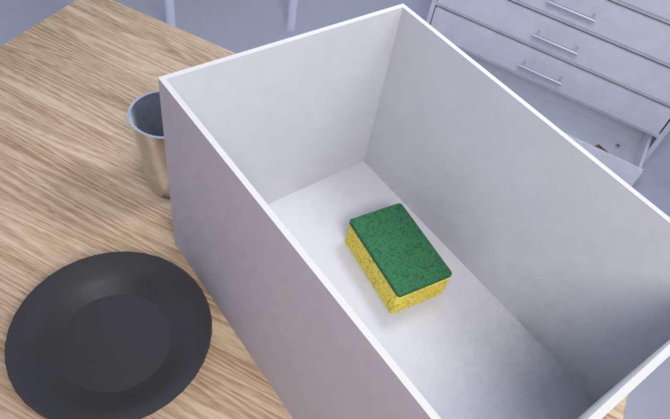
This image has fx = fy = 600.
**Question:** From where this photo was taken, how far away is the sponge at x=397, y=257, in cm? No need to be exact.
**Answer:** Approximately 62 cm.

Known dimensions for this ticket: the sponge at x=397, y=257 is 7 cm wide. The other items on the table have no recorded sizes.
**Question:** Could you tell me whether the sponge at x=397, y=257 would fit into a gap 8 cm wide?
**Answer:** yes

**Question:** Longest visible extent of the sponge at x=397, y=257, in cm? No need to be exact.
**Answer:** It's 10 cm long.

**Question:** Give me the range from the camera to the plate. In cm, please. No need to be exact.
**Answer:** That's 52 cm.

